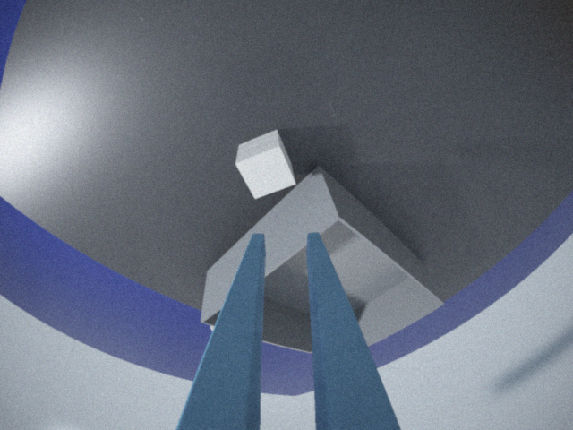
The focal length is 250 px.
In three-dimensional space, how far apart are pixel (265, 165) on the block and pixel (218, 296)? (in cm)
Just about 15.4 centimetres.

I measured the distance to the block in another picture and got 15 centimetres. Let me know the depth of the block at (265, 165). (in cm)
19.1 centimetres.

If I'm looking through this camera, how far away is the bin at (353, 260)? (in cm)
Around 32.6 centimetres.

